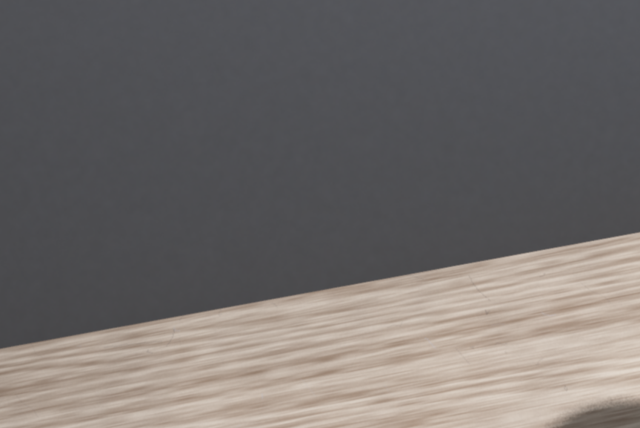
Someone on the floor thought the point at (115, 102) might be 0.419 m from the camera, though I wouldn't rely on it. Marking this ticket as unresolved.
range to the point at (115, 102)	0.418 m.
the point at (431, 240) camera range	0.514 m.
